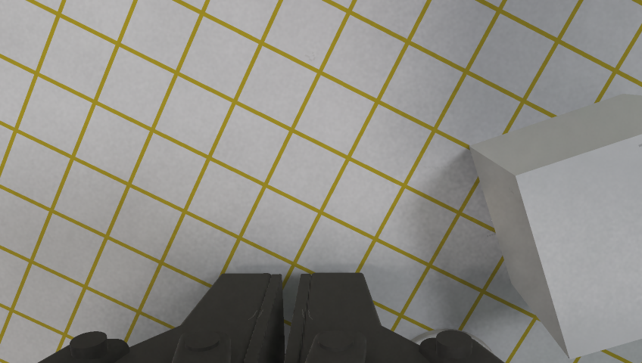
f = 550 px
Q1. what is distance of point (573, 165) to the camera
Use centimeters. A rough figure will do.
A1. 7 centimeters

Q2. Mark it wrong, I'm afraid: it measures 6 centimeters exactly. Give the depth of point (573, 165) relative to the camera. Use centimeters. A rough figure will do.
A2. 6 centimeters

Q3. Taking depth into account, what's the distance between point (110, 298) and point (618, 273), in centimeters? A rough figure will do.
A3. 7 centimeters

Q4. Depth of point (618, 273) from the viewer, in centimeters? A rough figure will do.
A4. 6 centimeters

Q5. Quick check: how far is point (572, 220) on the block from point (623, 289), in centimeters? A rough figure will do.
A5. 1 centimeter

